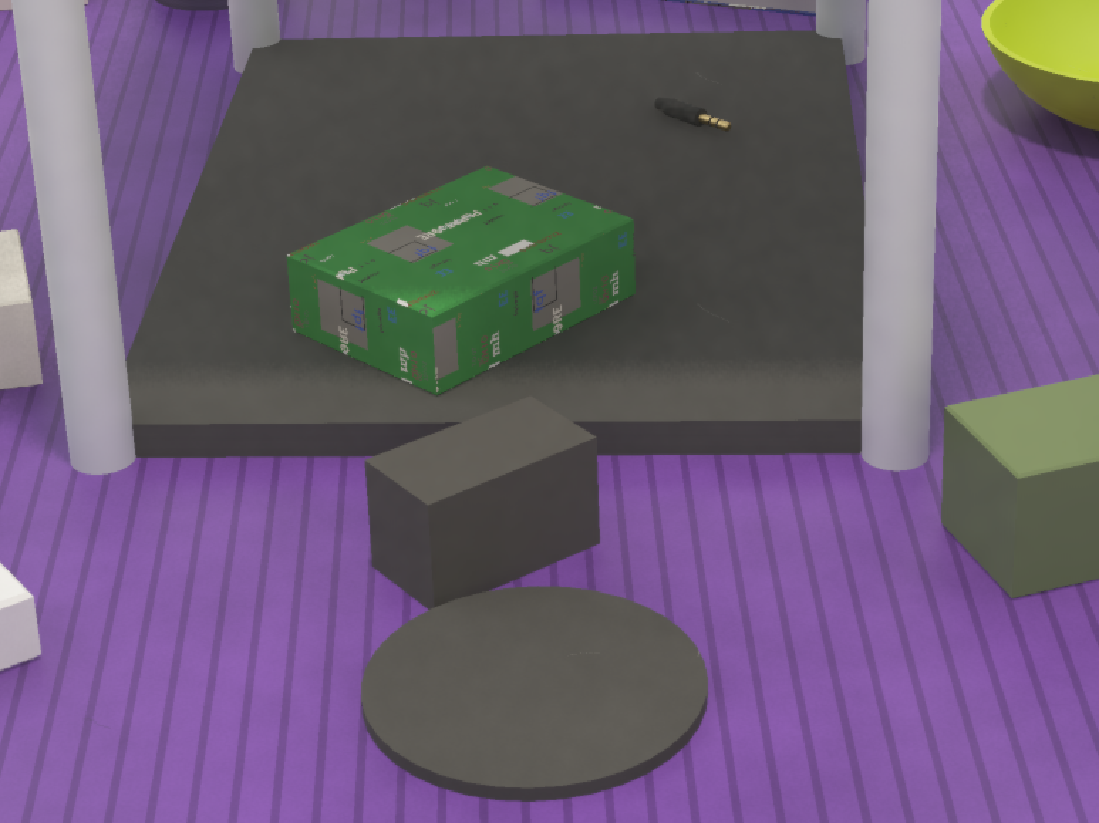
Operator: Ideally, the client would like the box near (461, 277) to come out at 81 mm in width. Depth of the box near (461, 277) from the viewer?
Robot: 814 mm
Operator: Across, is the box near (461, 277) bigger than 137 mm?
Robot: no
